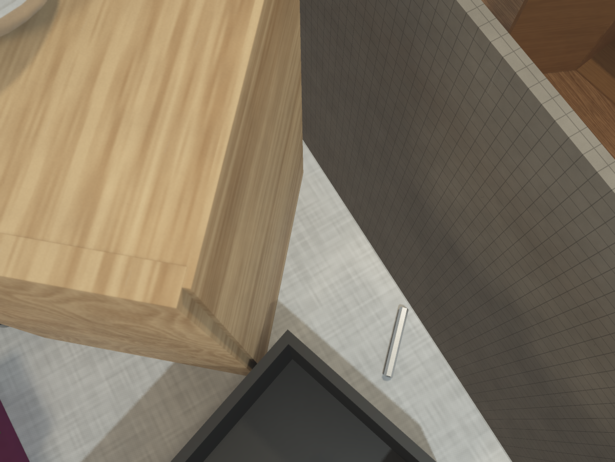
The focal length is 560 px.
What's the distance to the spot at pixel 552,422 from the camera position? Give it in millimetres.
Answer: 825
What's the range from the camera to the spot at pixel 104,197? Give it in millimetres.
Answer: 229
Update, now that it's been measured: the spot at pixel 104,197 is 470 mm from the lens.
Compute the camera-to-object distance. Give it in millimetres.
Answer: 470
